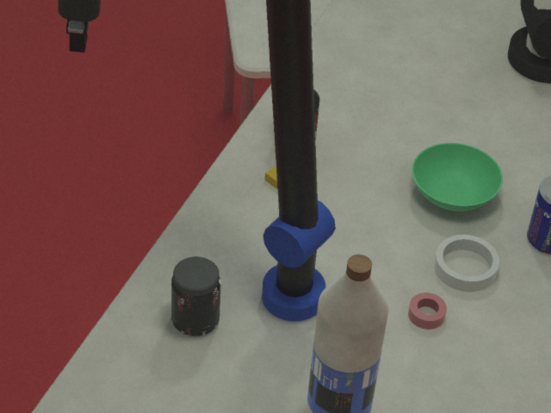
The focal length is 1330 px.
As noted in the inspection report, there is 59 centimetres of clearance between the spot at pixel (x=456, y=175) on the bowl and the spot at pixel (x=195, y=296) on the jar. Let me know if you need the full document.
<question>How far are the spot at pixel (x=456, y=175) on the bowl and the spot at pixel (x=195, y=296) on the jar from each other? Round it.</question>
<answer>59 centimetres</answer>
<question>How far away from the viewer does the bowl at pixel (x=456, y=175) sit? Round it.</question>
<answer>about 235 centimetres</answer>
